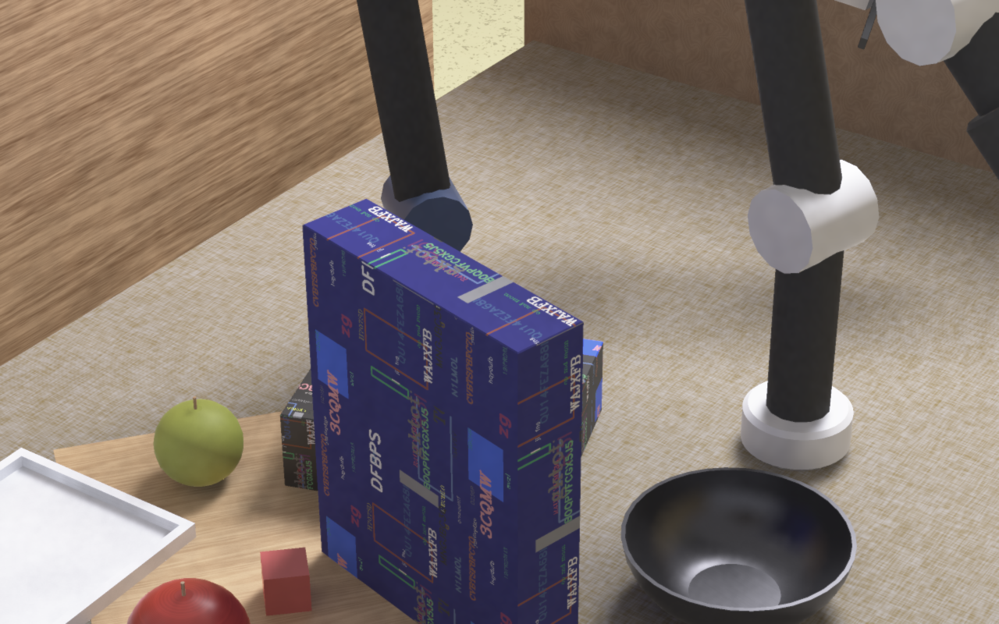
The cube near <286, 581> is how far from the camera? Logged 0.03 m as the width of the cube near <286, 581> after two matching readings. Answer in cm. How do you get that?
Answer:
Actual size ≈ 3.0 cm, as given
Endpoints: (262, 583), (309, 578)
Size in the image = √((309 − 262)² + (583 − 578)²) = 47 px
Focal length ≈ 2200 px
Distance = focal length × actual size ÷ size in the image = 2200 × 3.0 ÷ 47 = 140.4 cm
